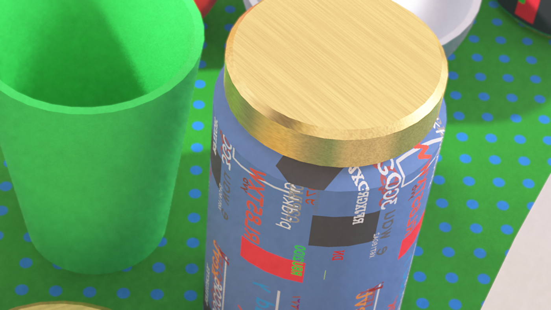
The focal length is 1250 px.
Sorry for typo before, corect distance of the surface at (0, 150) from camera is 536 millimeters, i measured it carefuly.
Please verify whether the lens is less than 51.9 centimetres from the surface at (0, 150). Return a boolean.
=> False
